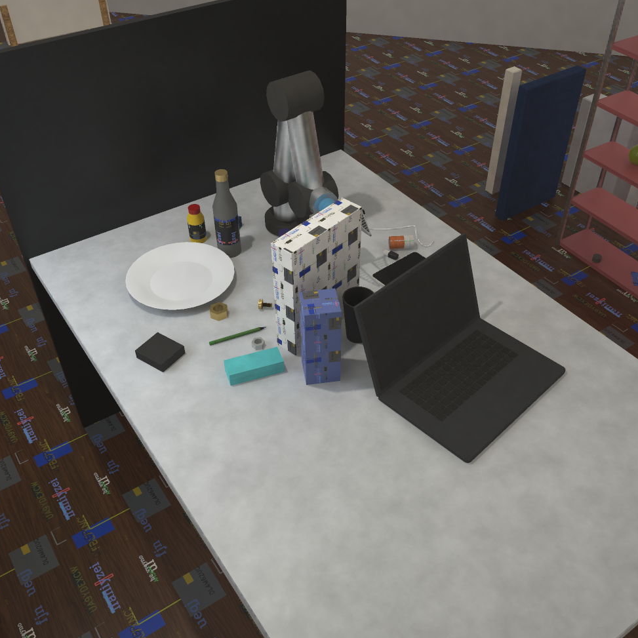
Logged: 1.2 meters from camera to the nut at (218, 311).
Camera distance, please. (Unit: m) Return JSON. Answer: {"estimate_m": 1.2}
